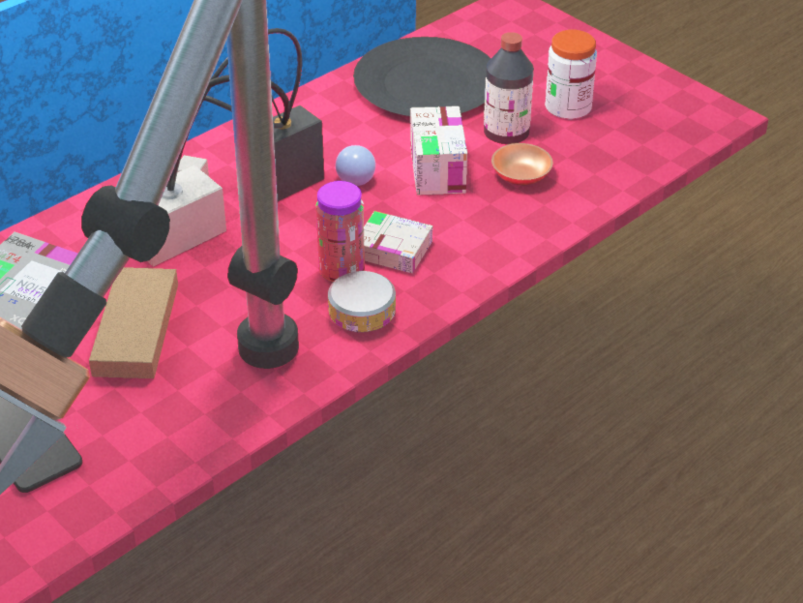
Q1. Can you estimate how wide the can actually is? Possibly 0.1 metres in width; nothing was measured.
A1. Maybe 0.08 metres.

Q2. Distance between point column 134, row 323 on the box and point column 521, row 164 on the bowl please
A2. Looks like 0.62 metres.

